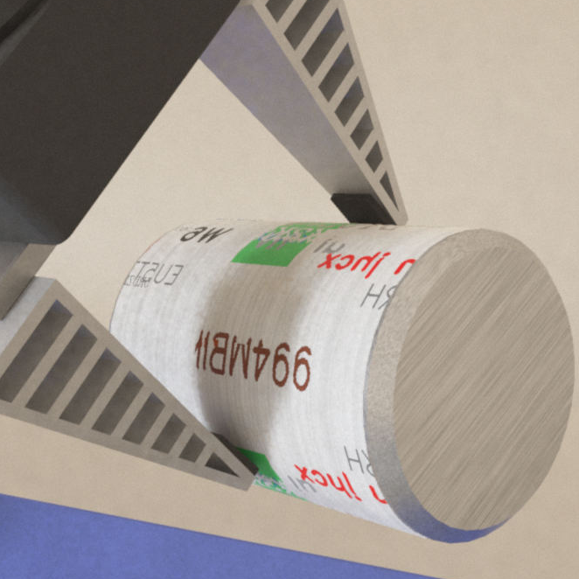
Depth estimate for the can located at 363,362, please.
24.8 centimetres from the camera.
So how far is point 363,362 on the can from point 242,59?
Estimated: 8.4 centimetres.
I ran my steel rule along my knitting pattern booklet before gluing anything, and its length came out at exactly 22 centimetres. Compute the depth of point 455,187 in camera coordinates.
The depth is 182.8 centimetres.
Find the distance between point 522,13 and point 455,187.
It comes to 42.4 centimetres.
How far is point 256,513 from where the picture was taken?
That's 151.9 centimetres.
